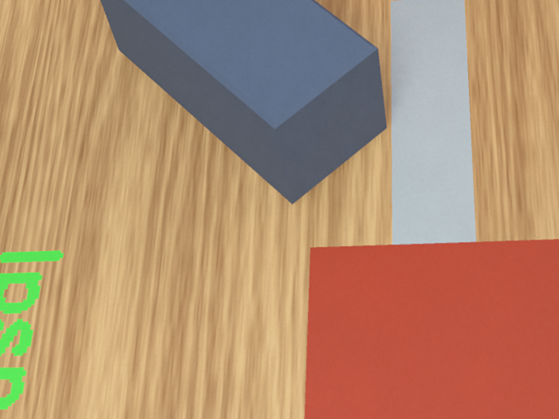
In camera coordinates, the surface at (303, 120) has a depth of 27.7 cm.
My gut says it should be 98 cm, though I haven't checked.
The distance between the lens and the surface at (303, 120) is 27.7 cm.
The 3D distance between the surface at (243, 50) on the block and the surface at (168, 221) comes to 4.5 cm.
